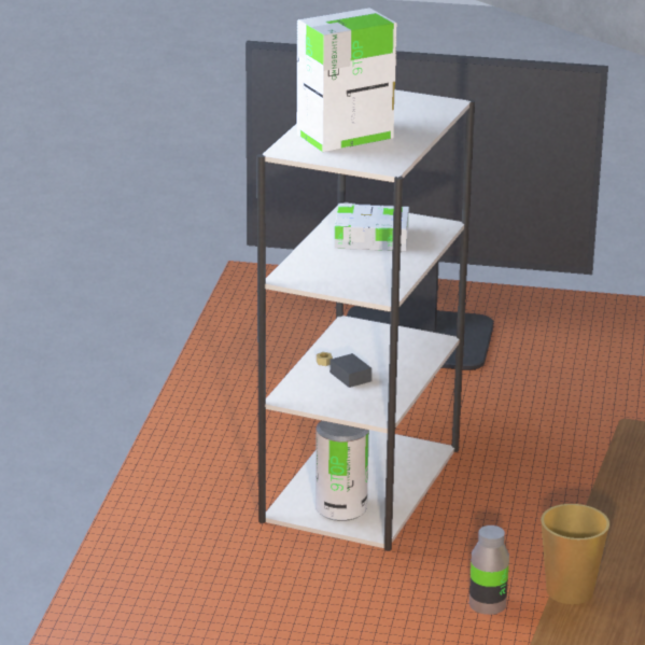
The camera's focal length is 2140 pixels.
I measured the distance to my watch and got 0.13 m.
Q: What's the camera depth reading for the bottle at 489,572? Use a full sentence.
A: The distance from the camera to the bottle at 489,572 is 2.5 m.
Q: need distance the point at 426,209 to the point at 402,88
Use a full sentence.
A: The straight-line distance between the point at 426,209 and the point at 402,88 is 0.18 m.
